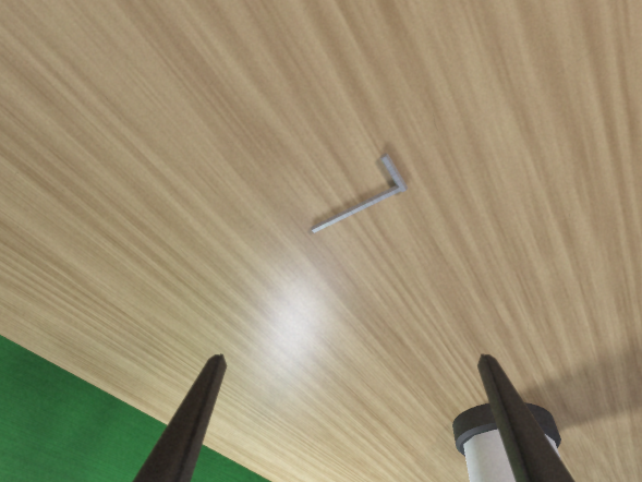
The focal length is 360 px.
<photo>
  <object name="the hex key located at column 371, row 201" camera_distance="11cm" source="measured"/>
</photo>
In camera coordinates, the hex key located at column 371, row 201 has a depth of 11cm.
